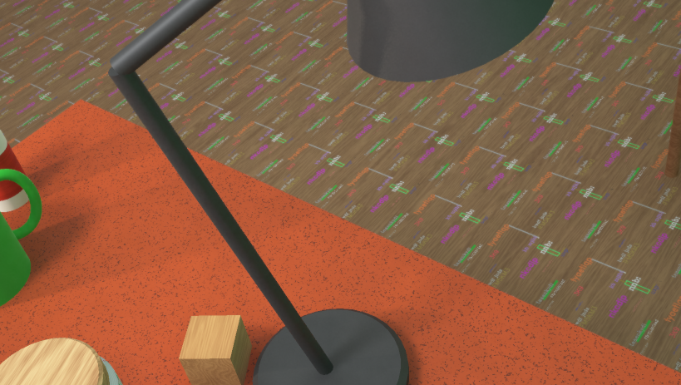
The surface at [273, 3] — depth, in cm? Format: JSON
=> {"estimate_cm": 262.2}
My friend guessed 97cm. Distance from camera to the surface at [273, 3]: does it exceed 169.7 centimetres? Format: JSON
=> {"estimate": true}
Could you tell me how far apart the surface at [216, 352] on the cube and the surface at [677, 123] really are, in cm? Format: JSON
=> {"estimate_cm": 137.6}
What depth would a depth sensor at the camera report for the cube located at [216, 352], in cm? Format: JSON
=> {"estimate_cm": 60.9}
